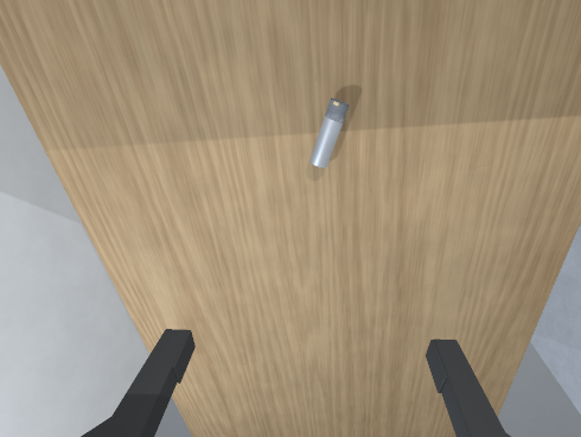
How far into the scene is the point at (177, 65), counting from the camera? 13.8 inches from the camera.
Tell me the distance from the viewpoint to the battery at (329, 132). Roughly 13.5 inches from the viewpoint.
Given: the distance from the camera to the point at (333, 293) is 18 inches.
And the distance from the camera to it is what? 18 inches, going by the figure you gave.
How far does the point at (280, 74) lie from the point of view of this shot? The camera is 13.1 inches from the point at (280, 74).
